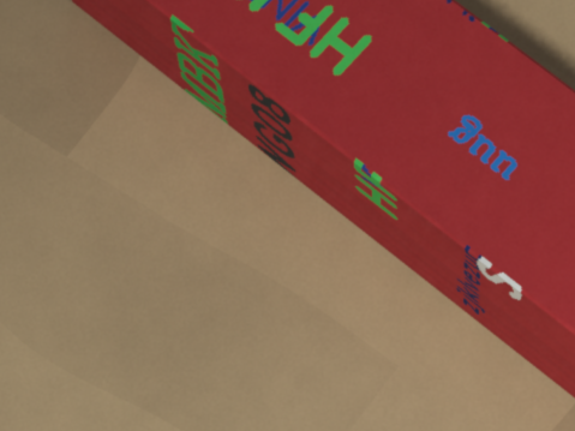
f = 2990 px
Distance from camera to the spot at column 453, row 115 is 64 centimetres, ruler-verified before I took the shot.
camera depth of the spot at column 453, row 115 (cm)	64
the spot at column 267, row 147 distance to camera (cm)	67.6
